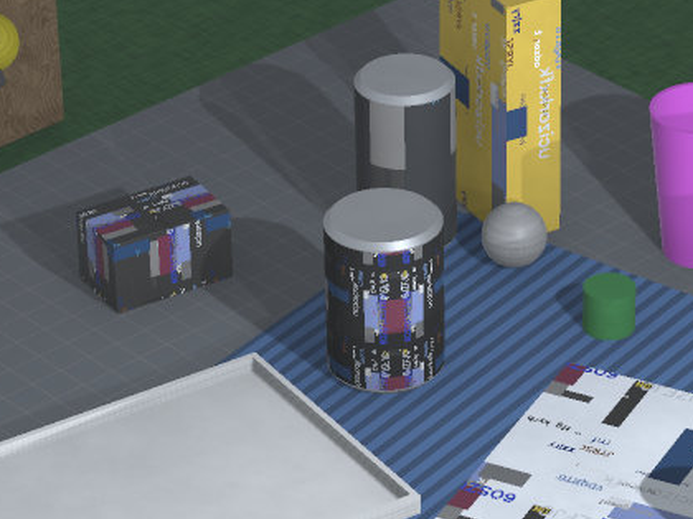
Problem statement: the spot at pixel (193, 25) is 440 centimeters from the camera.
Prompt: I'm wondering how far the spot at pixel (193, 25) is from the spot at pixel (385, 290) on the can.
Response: Straight line: 206 centimeters.

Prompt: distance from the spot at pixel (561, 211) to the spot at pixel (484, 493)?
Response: Straight line: 34 centimeters.

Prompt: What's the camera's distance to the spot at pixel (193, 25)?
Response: 440 centimeters.

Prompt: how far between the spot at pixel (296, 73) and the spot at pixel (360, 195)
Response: It comes to 38 centimeters.

